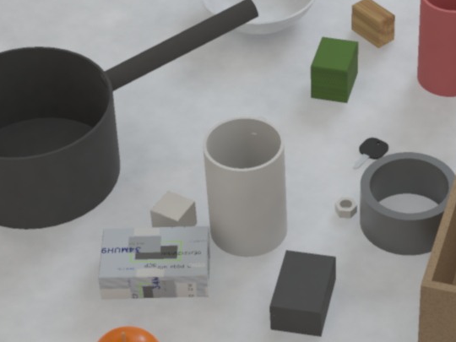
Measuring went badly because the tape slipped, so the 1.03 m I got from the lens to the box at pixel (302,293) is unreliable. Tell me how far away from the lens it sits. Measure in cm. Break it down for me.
True span ≈ 5.1 cm
Edges: (275, 286), (330, 300)
Span in pixels = √((330 − 275)² + (300 − 286)²) = 57 px
Focal length ≈ 1510 px
Depth = focal length × true span / span in pixels = 1510 × 5.1 / 57 = 135.1 cm
